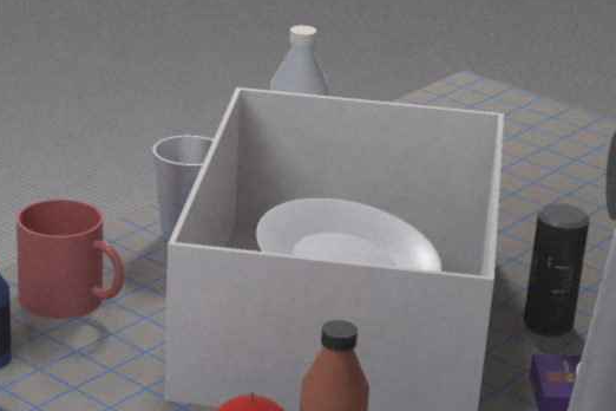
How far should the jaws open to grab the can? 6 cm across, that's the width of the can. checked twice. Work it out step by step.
Real size ≈ 6.0 cm (given)
Answer: 6.0 cm
